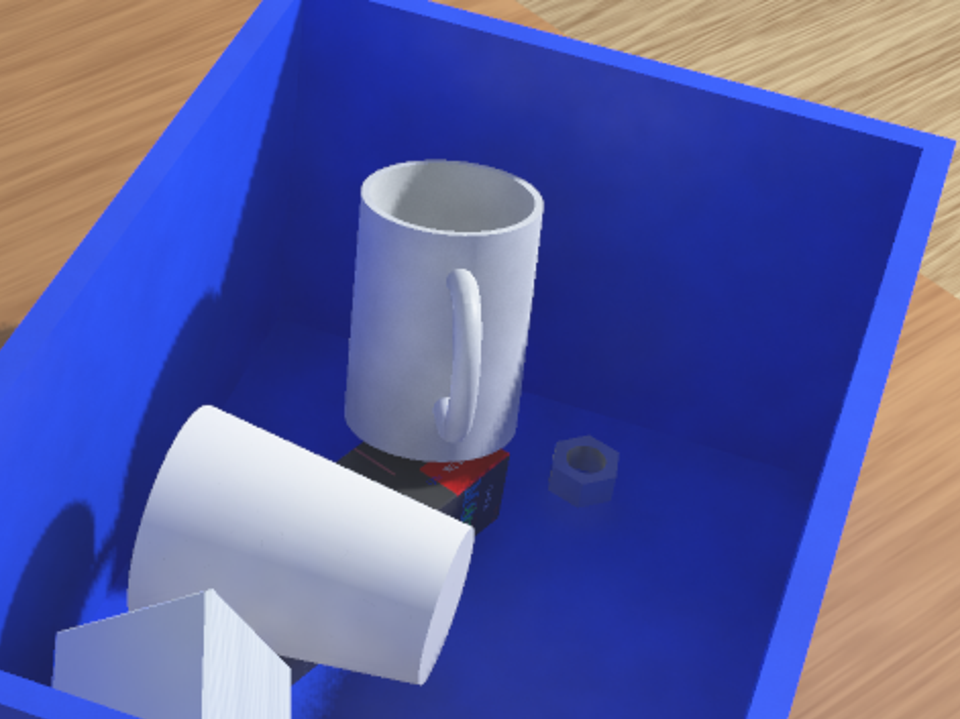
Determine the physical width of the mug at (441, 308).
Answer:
Approximately 6.5 cm.
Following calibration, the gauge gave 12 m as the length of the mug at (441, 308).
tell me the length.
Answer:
Roughly 11.5 cm. The 12 m figure must have the wrong number or unit.
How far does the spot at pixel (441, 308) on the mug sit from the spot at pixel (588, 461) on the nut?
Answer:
Approximately 13.3 cm.
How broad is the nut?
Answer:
Approximately 2.4 cm.
